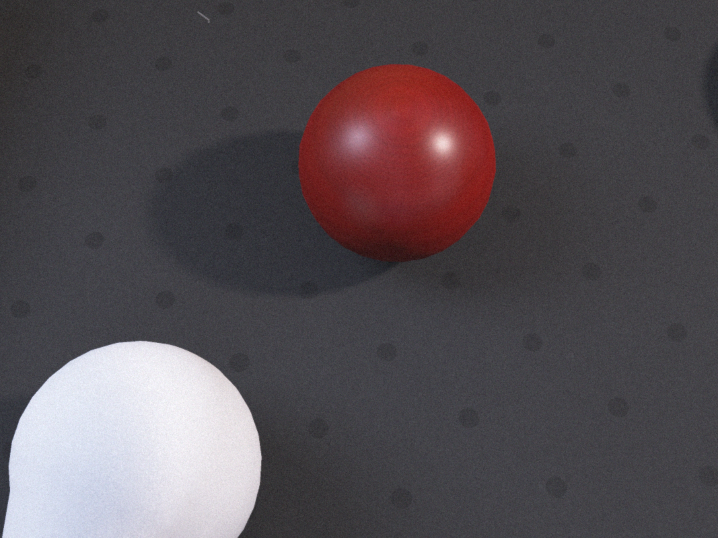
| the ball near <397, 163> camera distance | 0.21 m |
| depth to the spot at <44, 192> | 0.251 m |
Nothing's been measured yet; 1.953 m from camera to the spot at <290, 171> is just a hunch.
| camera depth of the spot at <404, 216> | 0.214 m |
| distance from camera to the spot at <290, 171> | 0.255 m |
